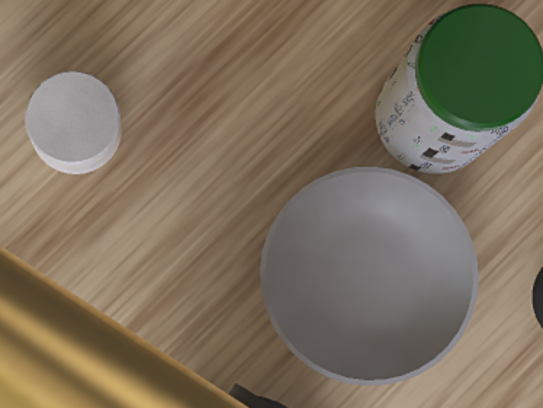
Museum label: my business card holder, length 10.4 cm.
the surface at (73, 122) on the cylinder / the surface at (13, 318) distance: 36.3 cm.
